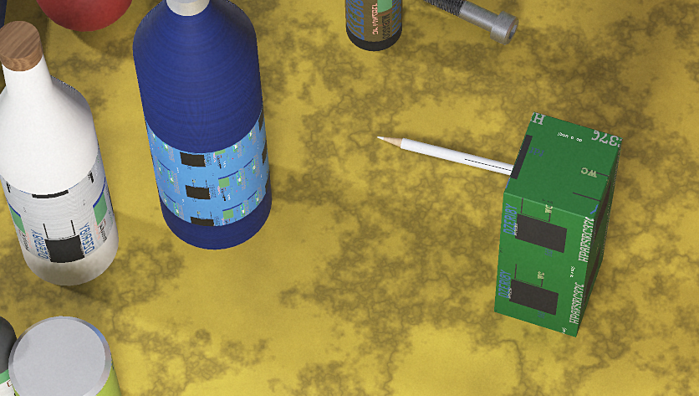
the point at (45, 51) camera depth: 6.6 ft
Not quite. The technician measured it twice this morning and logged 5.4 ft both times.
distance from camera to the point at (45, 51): 5.4 ft
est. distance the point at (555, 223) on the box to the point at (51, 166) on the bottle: 1 ft
